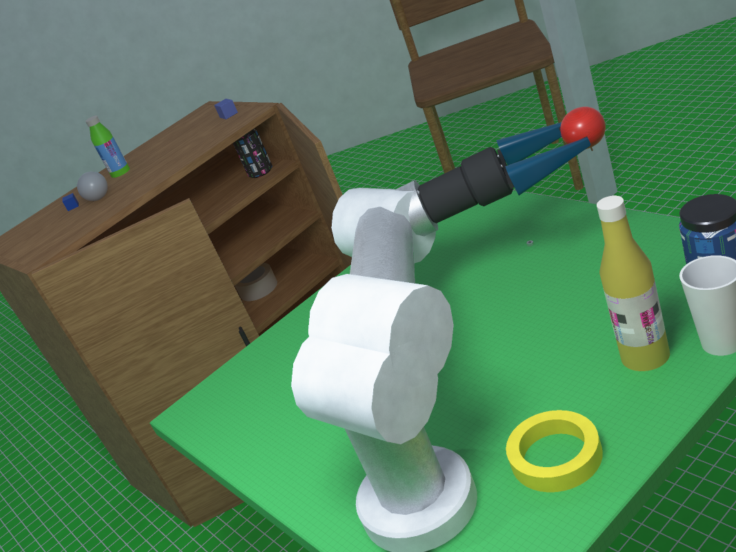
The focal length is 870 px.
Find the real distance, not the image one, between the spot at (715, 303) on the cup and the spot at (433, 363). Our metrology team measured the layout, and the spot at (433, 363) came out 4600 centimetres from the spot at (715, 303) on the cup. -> 4600 centimetres can't be right. It looks like about 35.4 centimetres.
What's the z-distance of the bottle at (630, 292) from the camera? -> ~103.2 centimetres.
